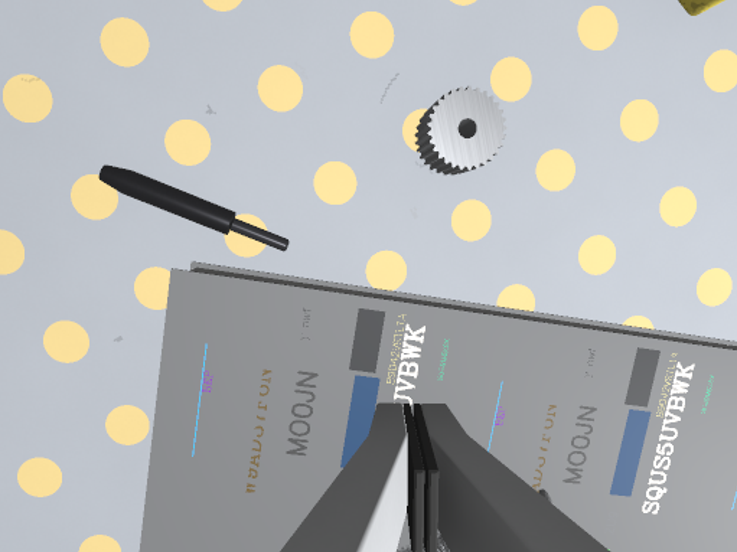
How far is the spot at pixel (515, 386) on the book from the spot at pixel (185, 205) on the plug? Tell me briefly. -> Roughly 0.11 m in a straight line.
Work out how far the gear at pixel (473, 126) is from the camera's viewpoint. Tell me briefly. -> Approximately 0.148 m.
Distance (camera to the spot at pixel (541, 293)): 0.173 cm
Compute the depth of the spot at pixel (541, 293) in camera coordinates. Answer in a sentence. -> It looks closer to 0.173 m, so I'd double-check that 0.173 cm.
